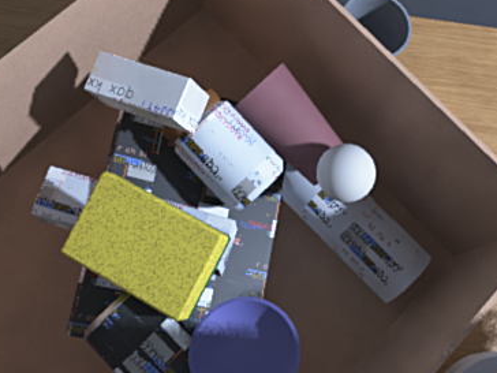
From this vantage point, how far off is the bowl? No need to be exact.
~60 centimetres.
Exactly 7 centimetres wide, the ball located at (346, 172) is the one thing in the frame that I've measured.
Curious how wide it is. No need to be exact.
7 centimetres.
